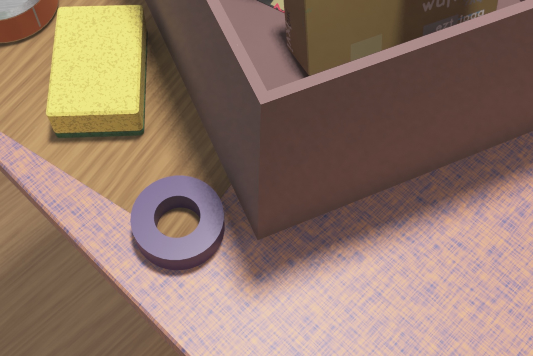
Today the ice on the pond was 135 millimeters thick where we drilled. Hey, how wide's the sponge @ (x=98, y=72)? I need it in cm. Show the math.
Depth ≈ 53.8 cm
Opposite edges: (51, 69), (146, 73)
Apparent span = √((146 − 51)² + (73 − 69)²) = 95 px
Focal length ≈ 710 px
Physical span = depth × apparent span / focal length = 53.8 × 95 / 710 = 7.2 cm
